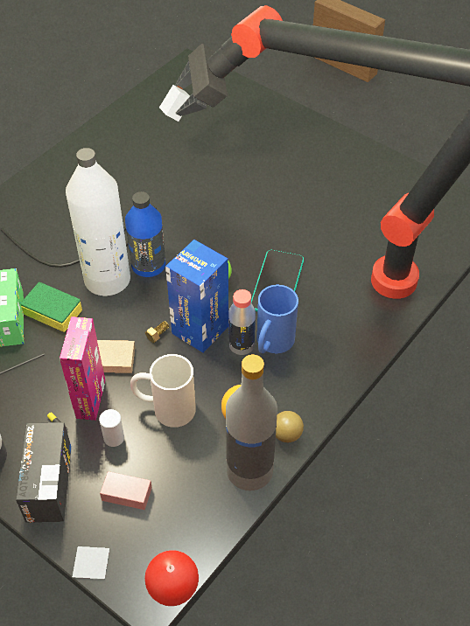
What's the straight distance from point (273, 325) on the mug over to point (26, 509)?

around 1.7 feet

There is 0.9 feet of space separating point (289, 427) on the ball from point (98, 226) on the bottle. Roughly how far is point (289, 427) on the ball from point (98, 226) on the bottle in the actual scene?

0.9 feet

